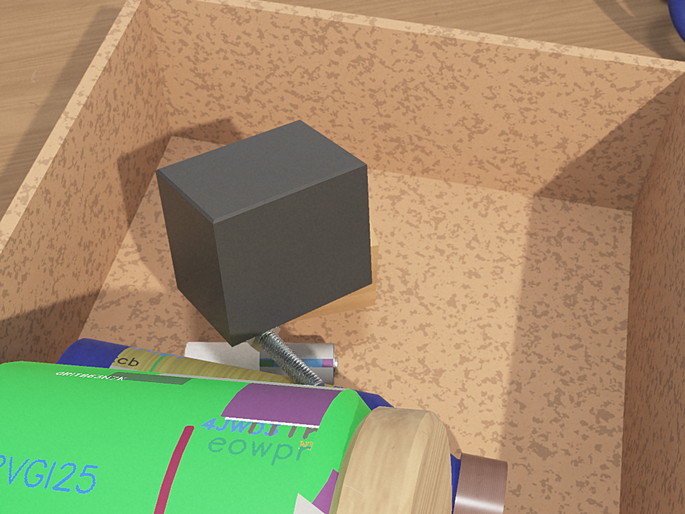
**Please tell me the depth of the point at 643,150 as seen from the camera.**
14 in

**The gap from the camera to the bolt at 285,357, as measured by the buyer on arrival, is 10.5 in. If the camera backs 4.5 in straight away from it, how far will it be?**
15 in

